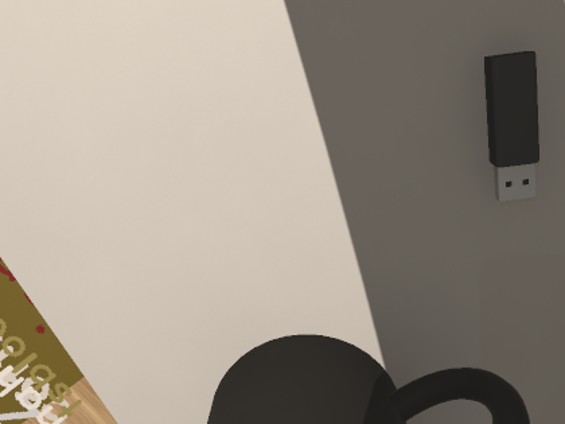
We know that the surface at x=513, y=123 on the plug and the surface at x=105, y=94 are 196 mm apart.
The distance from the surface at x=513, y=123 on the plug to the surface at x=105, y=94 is 196 mm.
